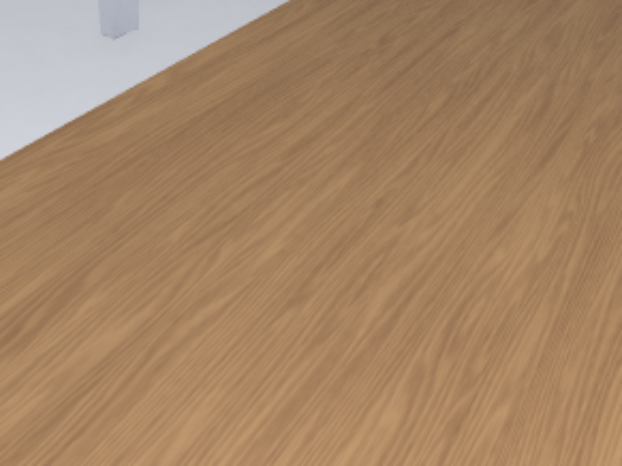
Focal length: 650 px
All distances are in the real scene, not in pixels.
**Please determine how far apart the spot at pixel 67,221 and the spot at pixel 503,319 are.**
~32.7 centimetres

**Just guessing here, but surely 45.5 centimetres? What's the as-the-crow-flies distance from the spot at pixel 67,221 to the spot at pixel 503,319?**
~32.7 centimetres

